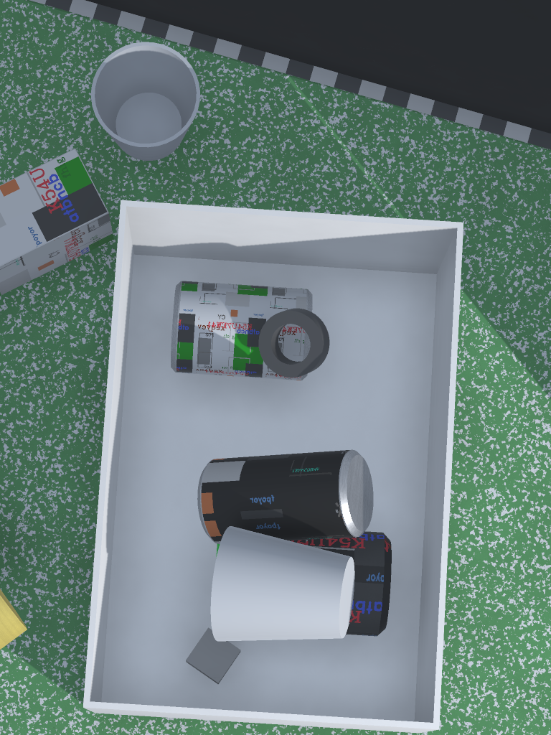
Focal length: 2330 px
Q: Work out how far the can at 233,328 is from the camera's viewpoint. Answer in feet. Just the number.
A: 6
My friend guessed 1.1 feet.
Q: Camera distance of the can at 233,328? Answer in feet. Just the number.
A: 6
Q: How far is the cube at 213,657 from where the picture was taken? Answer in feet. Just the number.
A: 6
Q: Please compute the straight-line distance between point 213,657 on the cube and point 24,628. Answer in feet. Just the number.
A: 2.1
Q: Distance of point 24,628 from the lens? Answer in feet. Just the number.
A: 4
